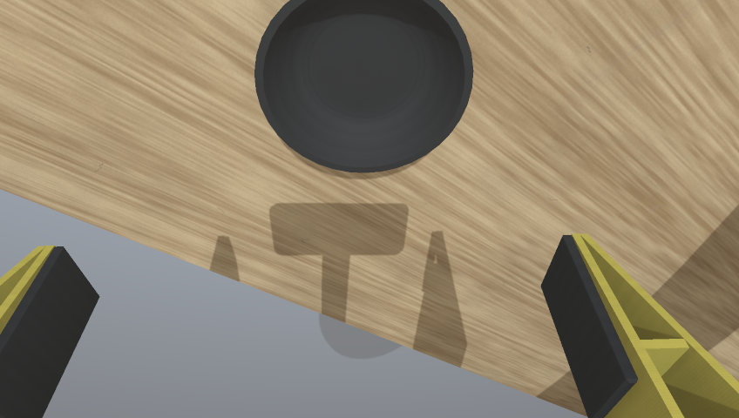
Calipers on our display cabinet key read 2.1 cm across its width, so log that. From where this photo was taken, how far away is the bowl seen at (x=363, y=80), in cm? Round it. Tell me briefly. 18 cm from the camera.
